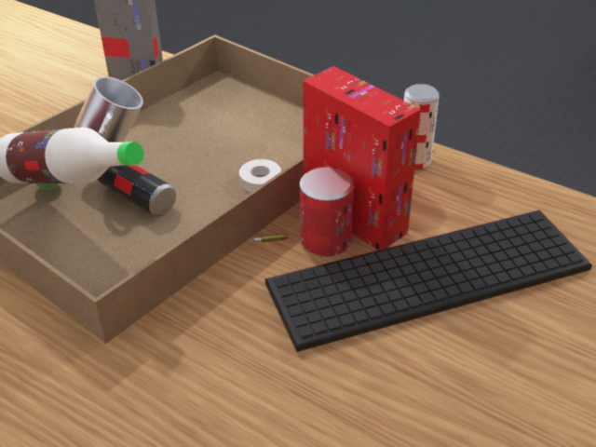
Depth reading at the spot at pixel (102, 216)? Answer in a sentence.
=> Seen from the camera, the spot at pixel (102, 216) lies at a depth of 1.174 metres.
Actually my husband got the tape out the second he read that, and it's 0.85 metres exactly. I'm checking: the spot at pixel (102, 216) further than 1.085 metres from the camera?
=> no
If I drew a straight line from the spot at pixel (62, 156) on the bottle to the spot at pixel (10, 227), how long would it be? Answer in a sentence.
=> The straight-line distance between the spot at pixel (62, 156) on the bottle and the spot at pixel (10, 227) is 0.145 metres.
